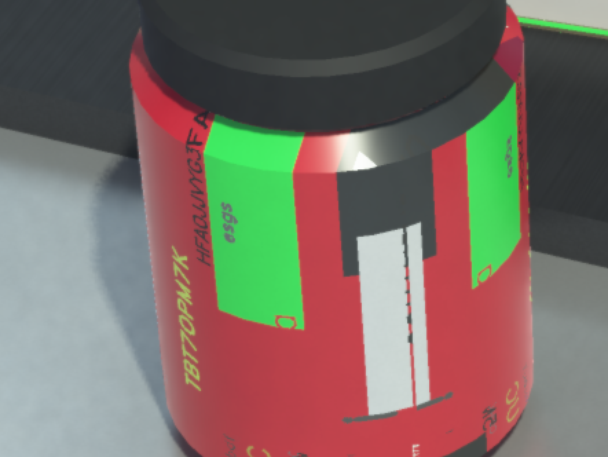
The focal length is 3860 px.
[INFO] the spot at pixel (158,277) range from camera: 691mm
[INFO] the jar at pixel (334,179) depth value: 650mm
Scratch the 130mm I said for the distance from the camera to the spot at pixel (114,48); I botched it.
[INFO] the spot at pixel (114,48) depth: 798mm
